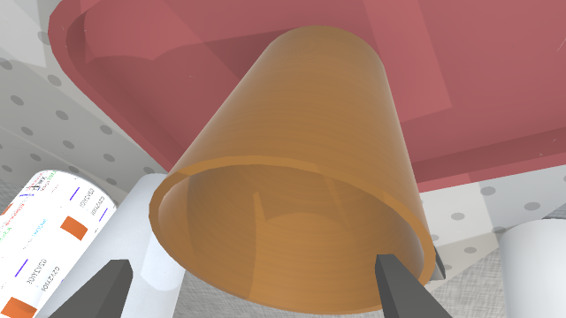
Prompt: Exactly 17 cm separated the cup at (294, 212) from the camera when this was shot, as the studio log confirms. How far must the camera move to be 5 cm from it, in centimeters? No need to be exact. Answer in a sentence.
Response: That would be 12 cm.

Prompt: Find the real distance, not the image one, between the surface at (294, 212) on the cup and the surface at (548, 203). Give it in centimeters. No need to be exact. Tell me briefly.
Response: Straight line: 15 cm.

